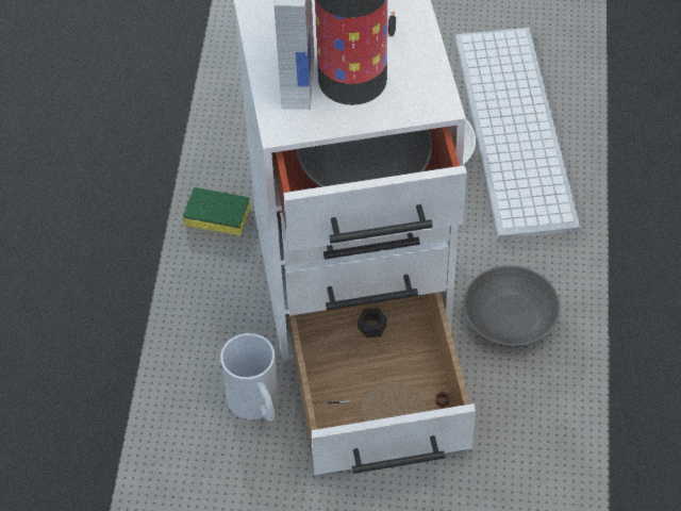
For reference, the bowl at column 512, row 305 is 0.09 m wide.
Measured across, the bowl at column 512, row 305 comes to 0.09 m.
